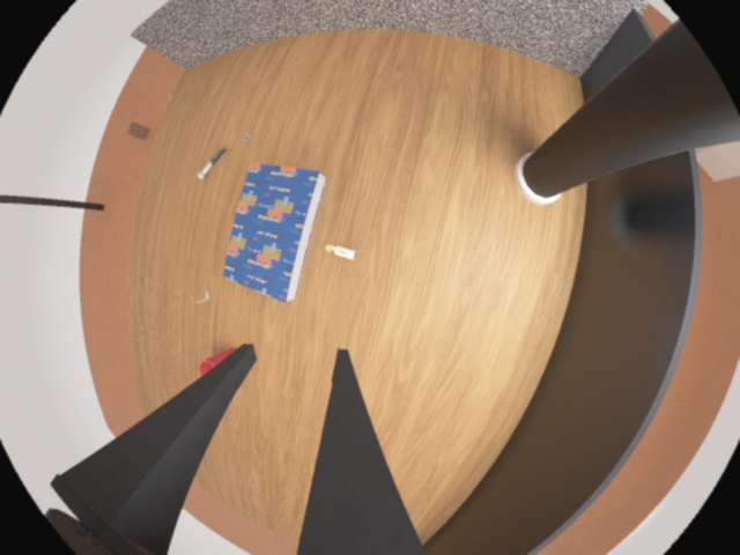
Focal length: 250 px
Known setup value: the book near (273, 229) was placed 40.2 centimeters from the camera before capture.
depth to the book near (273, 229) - 40.2 centimeters
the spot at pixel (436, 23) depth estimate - 31.5 centimeters
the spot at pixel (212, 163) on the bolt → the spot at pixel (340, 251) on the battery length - 38 centimeters
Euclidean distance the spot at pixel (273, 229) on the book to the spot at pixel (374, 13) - 51.4 centimeters
